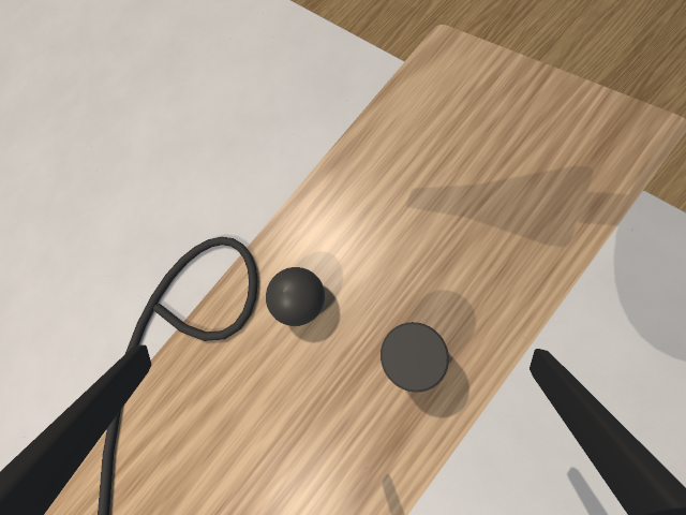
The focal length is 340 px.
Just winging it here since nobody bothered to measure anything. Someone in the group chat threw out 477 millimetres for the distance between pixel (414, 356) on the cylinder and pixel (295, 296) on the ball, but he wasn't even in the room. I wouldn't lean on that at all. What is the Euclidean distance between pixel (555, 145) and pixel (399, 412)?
approx. 214 millimetres
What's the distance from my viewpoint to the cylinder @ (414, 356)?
approx. 180 millimetres
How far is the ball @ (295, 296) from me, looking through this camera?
approx. 209 millimetres
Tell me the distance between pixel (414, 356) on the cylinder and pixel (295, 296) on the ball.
approx. 79 millimetres
